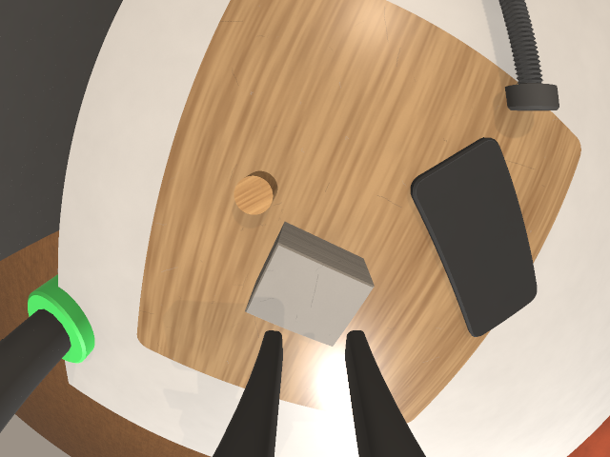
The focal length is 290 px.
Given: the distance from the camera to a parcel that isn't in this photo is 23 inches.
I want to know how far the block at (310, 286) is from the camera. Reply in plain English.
Estimated at 6.1 inches.
